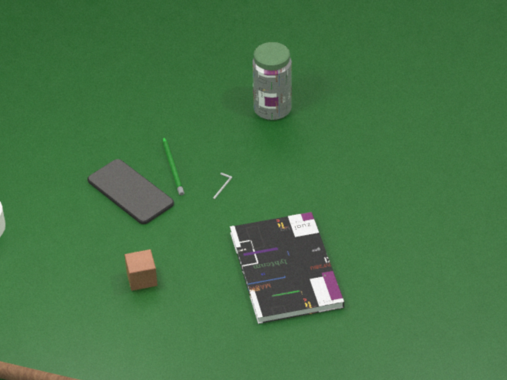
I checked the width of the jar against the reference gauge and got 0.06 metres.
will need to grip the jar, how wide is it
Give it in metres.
Width-wise, the jar comes in at 0.06 metres.
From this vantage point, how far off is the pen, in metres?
Relative to the camera, the pen sits at a depth of 2.42 metres.
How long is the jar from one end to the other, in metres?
The span of the jar along its longest direction is 0.13 metres.
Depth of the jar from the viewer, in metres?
Along the camera's viewing axis, the jar is 2.43 metres out.
